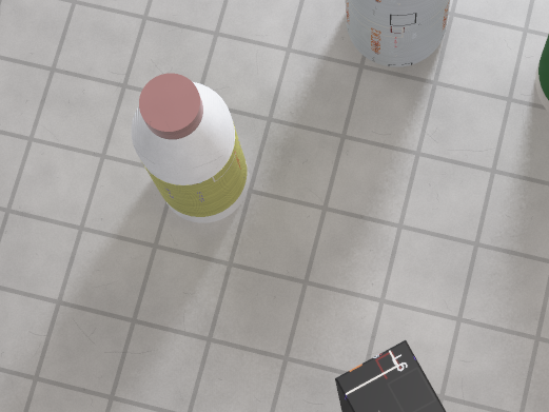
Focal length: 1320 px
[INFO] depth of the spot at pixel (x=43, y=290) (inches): 30.4
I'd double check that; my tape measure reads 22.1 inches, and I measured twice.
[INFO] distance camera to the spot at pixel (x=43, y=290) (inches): 22.1
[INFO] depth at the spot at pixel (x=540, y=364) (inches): 21.2
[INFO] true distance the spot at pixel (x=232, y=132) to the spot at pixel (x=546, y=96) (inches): 5.6
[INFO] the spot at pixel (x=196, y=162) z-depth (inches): 19.3
